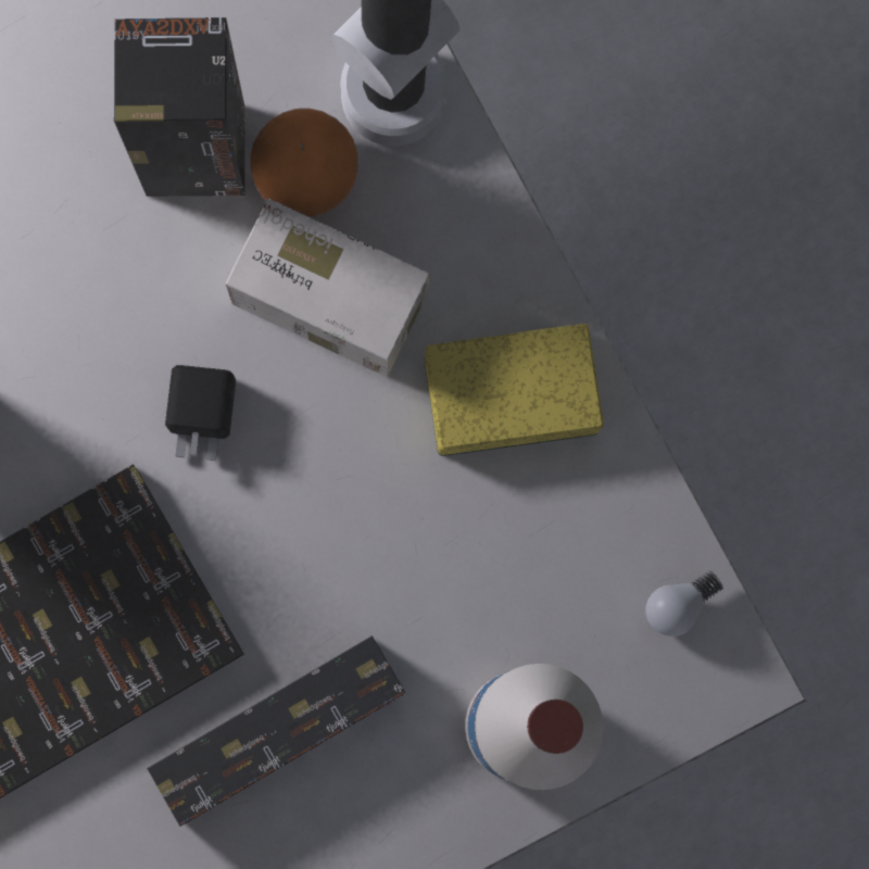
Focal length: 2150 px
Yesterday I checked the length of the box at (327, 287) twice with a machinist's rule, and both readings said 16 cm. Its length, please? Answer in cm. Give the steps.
True span ~ 16.0 cm (your figure)
No estimate is needed, so the answer is 16.0 cm.
